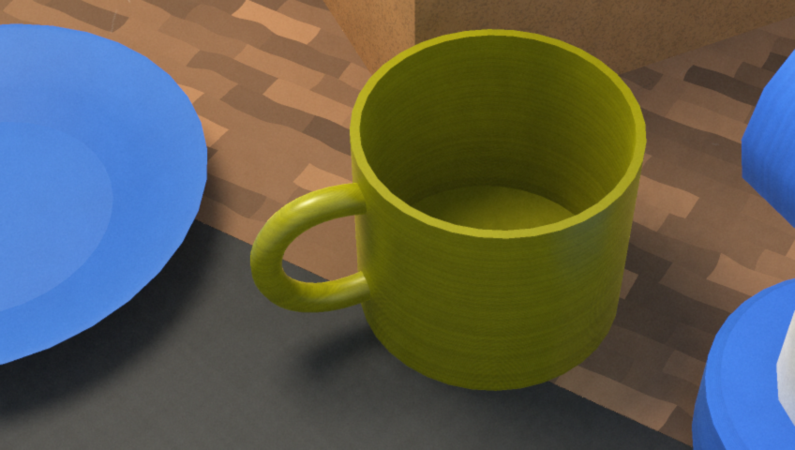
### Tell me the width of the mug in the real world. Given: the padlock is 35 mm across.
Just about 97 mm.

